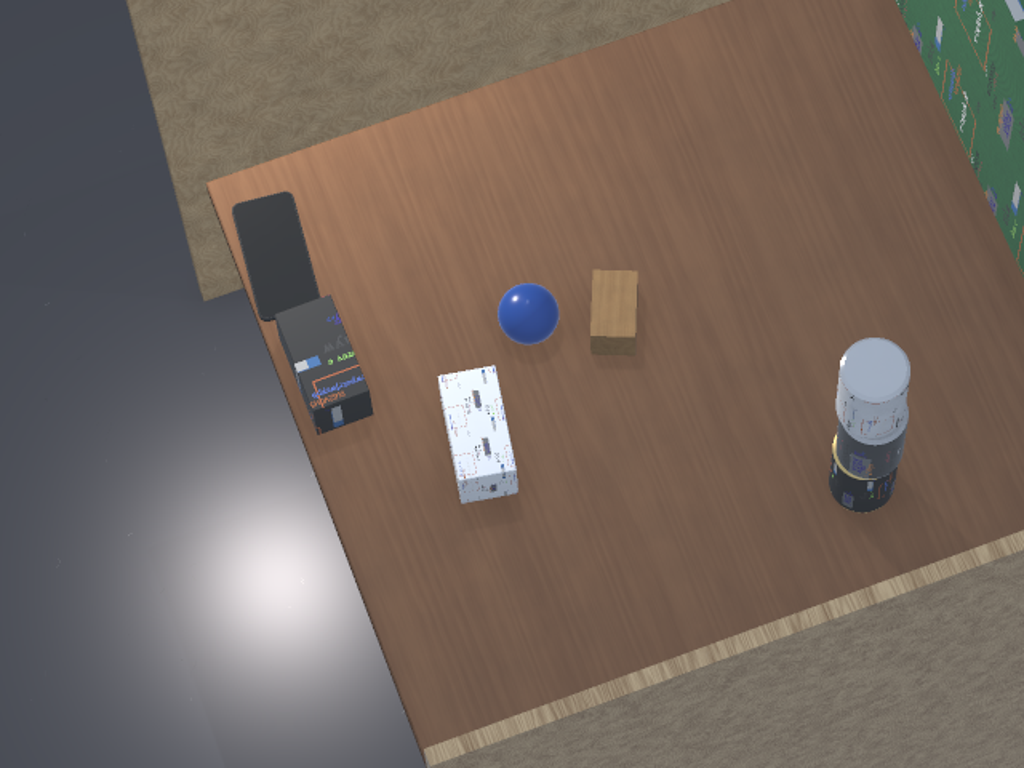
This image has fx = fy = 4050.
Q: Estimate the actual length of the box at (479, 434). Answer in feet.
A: 0.5
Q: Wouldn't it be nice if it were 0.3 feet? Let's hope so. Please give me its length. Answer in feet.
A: 0.5
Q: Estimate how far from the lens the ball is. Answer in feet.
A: 15
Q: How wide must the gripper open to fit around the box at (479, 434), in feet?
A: 0.2
